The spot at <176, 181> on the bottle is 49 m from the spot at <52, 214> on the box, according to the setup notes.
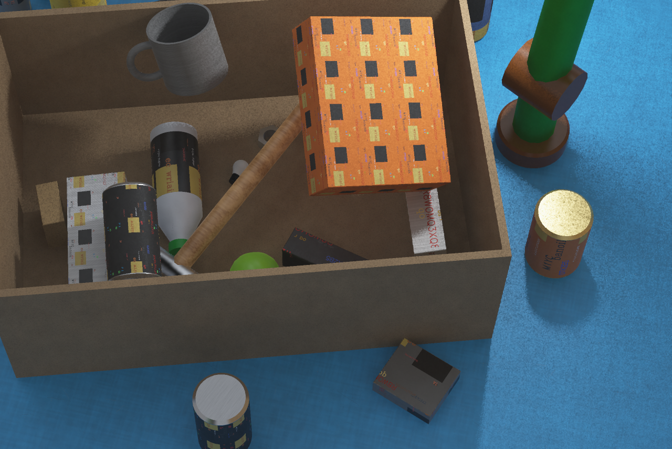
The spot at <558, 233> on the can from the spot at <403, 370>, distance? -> approximately 0.26 m
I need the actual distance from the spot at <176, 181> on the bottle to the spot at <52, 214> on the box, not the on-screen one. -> Roughly 0.16 m. The 49 m figure must have the wrong number or unit.
